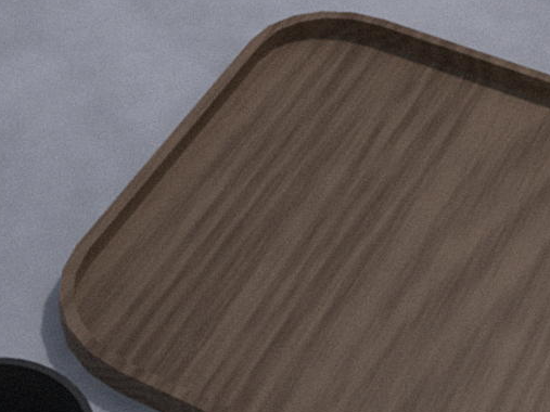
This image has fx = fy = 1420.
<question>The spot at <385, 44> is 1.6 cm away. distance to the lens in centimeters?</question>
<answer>I think there's been a mix-up: it looks like 78.4 cm, not 1.6 cm.</answer>
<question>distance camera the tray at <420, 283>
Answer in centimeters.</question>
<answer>65.9 cm.</answer>
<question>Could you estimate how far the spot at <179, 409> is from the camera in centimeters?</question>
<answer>58.8 cm.</answer>
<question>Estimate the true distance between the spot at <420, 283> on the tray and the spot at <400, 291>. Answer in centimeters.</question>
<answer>1.1 cm.</answer>
